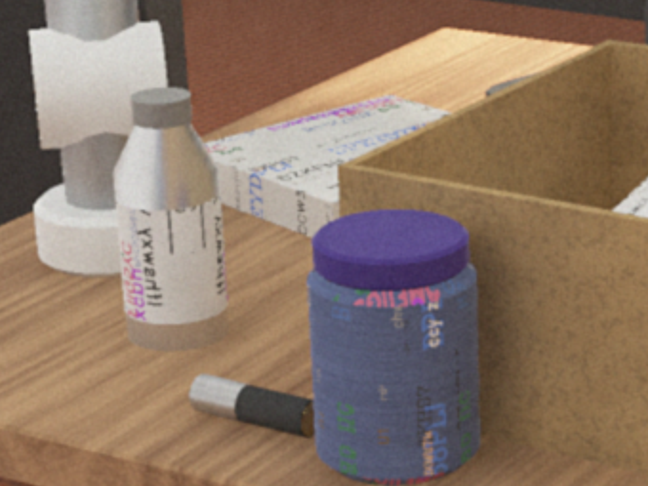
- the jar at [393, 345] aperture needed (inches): 2.9
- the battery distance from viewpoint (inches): 41
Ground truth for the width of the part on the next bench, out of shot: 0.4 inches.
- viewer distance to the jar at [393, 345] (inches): 37.7
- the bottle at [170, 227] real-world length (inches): 5.3
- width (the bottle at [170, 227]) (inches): 2
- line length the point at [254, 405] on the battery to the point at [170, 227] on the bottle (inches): 4.9
